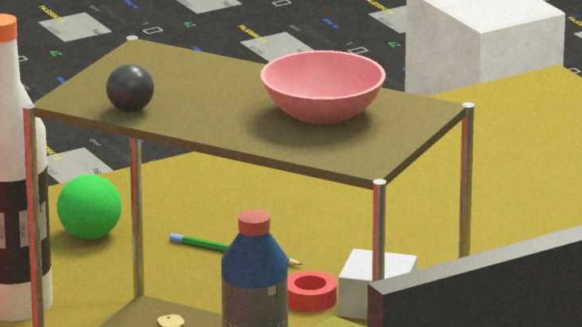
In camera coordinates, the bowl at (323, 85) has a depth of 2.51 m.
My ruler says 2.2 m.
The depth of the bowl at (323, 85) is 2.2 m.
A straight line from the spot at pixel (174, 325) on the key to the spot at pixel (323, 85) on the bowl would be 0.28 m long.
